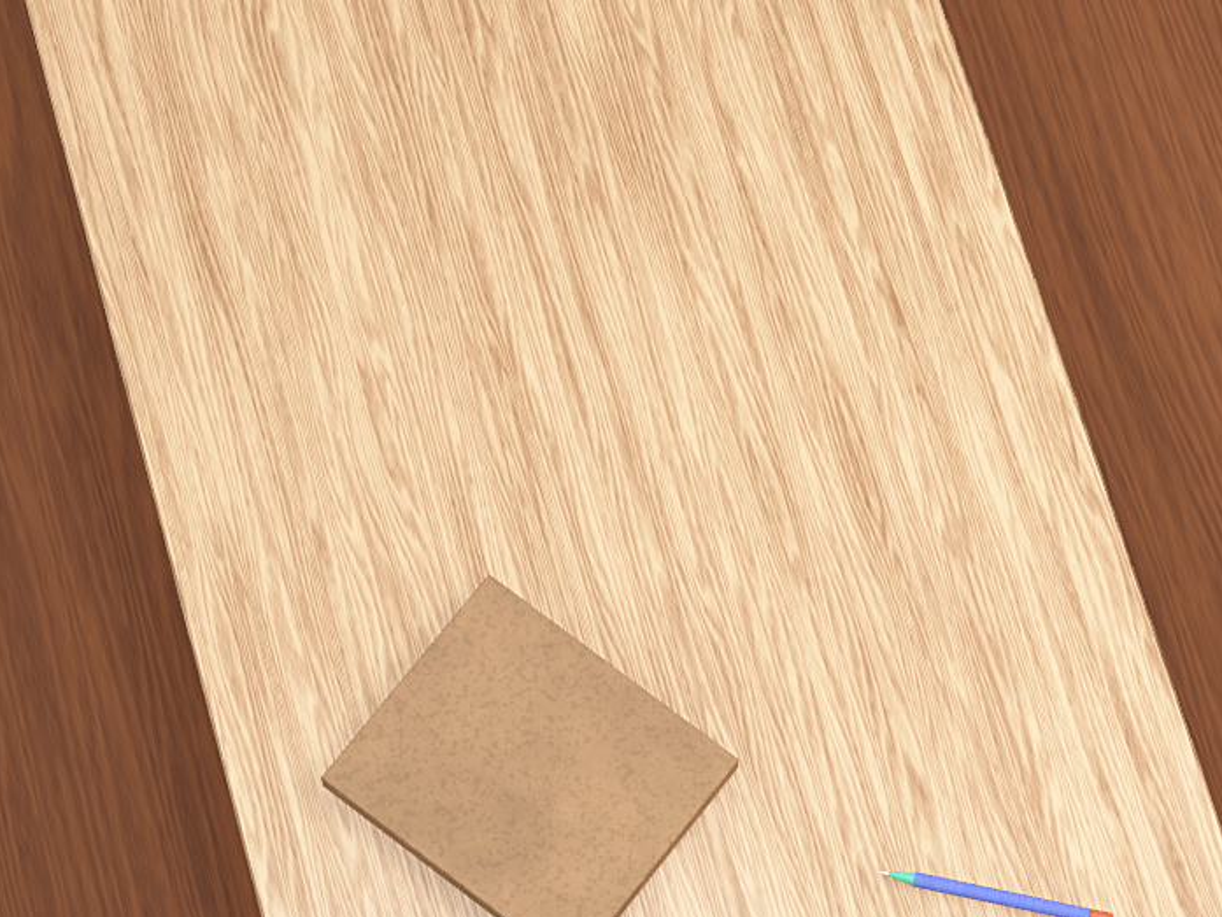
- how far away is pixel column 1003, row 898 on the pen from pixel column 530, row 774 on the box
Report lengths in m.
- 0.3 m
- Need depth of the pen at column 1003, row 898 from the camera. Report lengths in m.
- 2.3 m
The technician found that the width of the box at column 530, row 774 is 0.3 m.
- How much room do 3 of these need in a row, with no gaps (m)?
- 0.9 m
